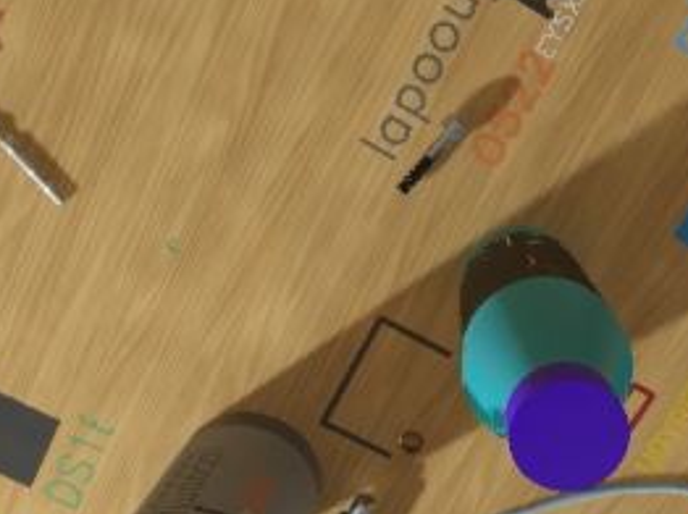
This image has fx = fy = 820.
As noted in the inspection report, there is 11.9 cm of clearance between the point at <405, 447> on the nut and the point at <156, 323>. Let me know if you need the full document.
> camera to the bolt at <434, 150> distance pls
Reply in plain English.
Seen from the camera, the bolt at <434, 150> lies at a depth of 32.4 cm.
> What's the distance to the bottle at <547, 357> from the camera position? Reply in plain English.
The z-distance from the camera to the bottle at <547, 357> is 20.6 cm.
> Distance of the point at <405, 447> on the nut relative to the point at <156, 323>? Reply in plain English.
The 3D distance between the point at <405, 447> on the nut and the point at <156, 323> comes to 11.9 cm.
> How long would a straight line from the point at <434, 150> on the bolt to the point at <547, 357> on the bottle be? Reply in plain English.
The point at <434, 150> on the bolt and the point at <547, 357> on the bottle are 13.7 cm apart.
